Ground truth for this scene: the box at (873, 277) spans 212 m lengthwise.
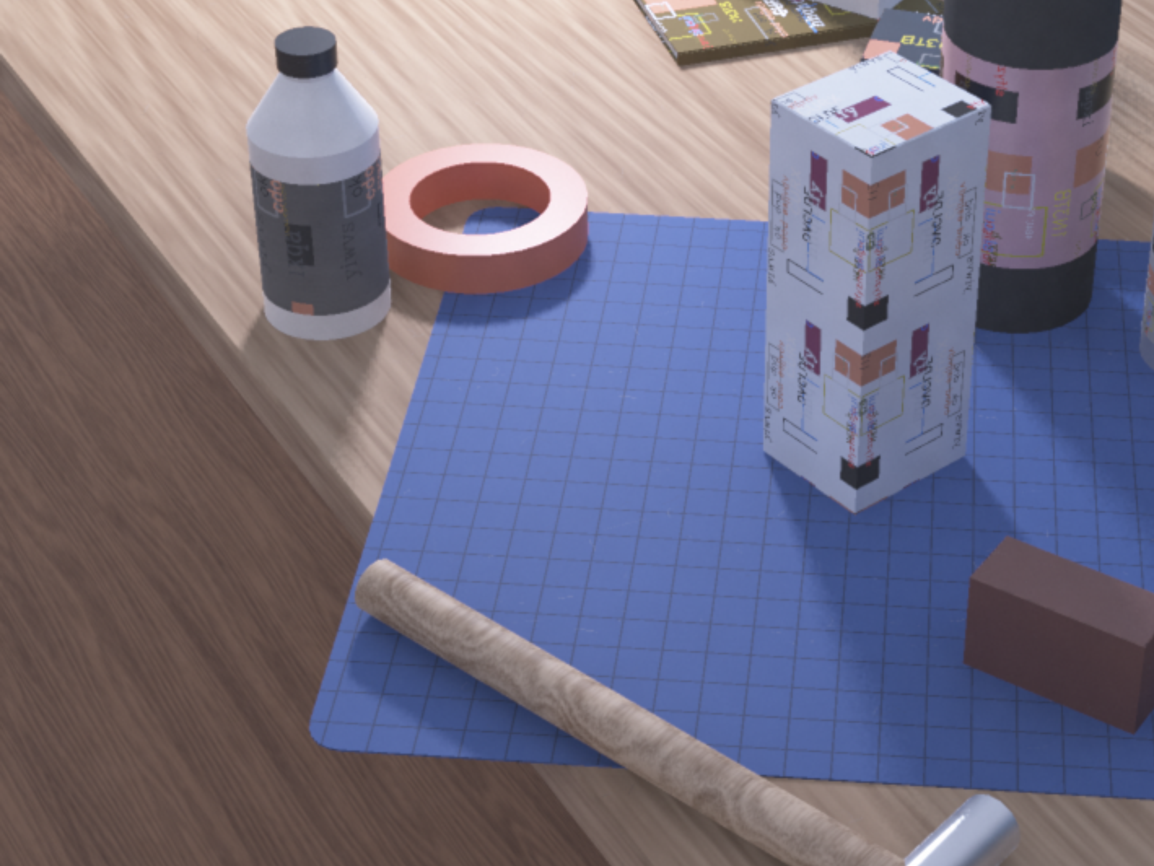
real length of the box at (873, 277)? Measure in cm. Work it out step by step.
212 m can't be right, so I'll go by the picture.
Distance from the camera ≈ 123.3 cm
Endpoints: (871, 505), (881, 55)
Size in pixels = √((881 − 871)² + (505 − 55)²) = 450 px
Focal length ≈ 2670 px
Real size = distance from the camera × size in pixels ÷ focal length = 123.3 × 450 ÷ 2670 = 20.8 cm
